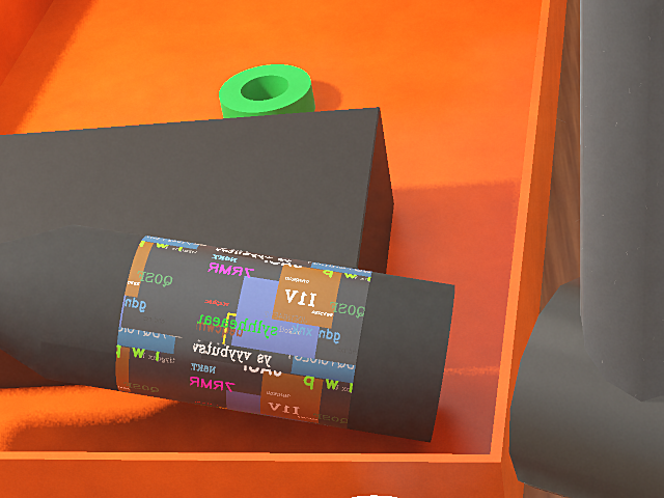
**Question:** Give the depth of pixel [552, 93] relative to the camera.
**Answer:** 987 mm

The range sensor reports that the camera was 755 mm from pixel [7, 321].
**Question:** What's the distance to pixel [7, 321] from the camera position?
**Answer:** 755 mm

